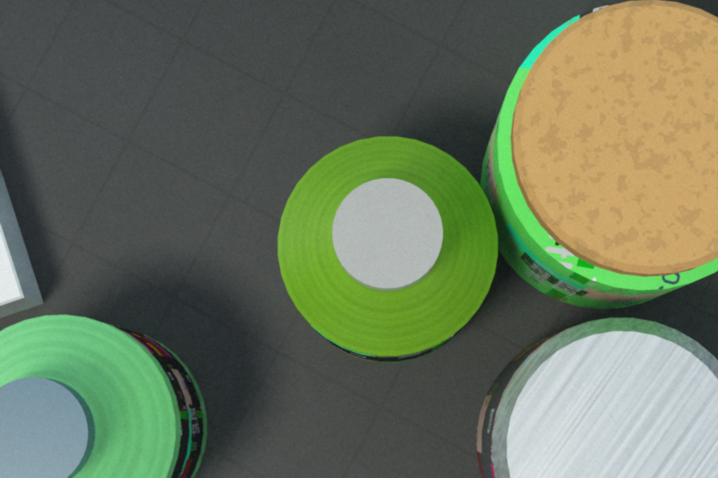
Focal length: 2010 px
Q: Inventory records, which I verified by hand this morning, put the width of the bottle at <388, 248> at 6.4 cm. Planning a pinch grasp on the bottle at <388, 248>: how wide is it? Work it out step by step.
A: True size = 6.4 cm, as given
There's nothing to calculate: the width is 6.4 cm.
